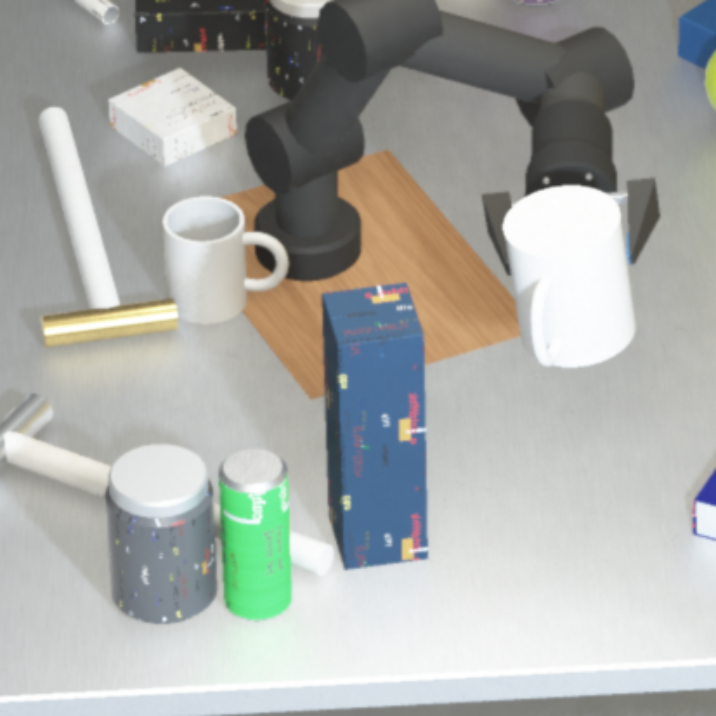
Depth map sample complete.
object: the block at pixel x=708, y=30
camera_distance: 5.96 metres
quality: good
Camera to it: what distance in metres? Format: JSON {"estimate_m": 5.96}
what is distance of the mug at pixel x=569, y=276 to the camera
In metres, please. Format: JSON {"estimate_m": 5.24}
